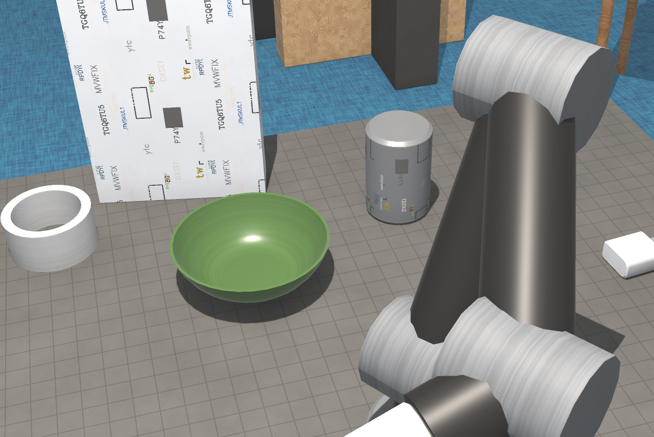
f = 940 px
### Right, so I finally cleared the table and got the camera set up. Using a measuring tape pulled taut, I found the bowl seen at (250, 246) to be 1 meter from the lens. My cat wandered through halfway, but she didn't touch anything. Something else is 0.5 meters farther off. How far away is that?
It works out to 1.5 meters.

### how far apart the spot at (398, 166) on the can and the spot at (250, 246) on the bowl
0.178 meters

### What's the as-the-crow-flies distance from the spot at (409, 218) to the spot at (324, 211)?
0.097 meters

